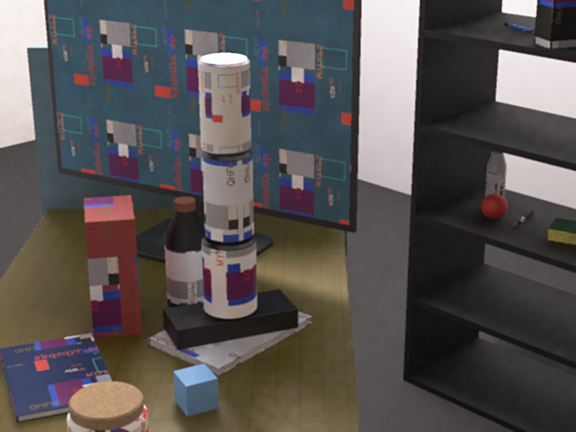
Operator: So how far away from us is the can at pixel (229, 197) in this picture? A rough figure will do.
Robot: 1.4 metres
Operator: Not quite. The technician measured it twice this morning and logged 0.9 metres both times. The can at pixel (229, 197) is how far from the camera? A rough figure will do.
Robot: 0.9 metres
